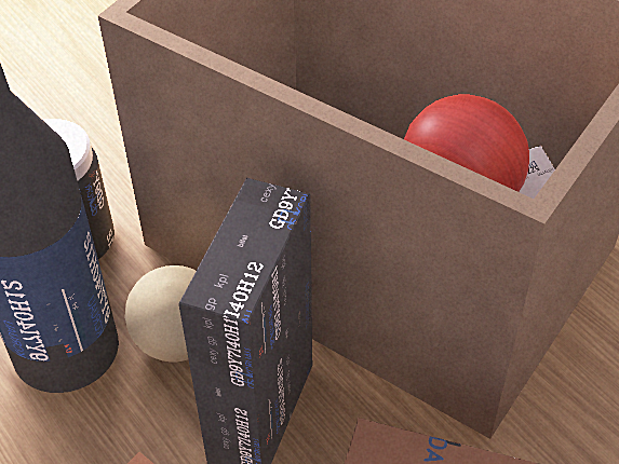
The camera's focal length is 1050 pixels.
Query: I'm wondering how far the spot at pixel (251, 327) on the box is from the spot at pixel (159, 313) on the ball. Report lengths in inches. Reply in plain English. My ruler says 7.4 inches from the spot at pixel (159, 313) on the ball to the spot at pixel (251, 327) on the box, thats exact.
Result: The vector from the spot at pixel (159, 313) on the ball to the spot at pixel (251, 327) on the box has a length of 7.4 inches.
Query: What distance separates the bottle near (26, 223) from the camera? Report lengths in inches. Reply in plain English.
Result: Seen from the camera, the bottle near (26, 223) lies at a depth of 27.3 inches.
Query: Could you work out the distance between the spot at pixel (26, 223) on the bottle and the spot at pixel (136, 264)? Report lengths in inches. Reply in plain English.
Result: Going straight from the spot at pixel (26, 223) on the bottle to the spot at pixel (136, 264) covers 9.7 inches.
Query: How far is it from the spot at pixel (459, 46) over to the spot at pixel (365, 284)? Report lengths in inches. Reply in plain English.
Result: Straight-line distance, the spot at pixel (459, 46) to the spot at pixel (365, 284): 9.1 inches.
